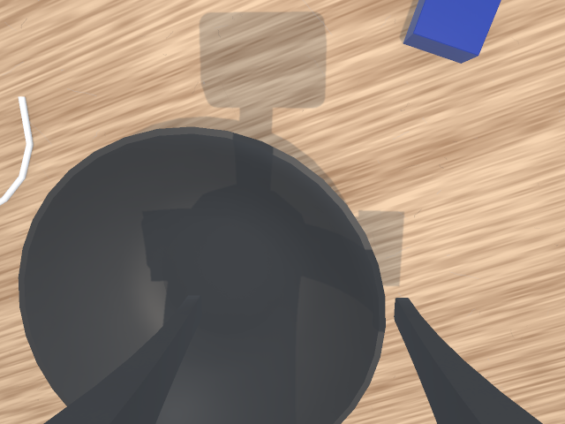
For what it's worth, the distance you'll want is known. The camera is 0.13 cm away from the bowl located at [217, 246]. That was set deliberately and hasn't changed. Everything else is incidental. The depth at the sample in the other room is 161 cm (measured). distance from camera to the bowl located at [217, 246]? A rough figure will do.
I think there's been a mix-up: it looks like 24 cm, not 0.13 cm.
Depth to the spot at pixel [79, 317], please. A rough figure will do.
approximately 23 cm
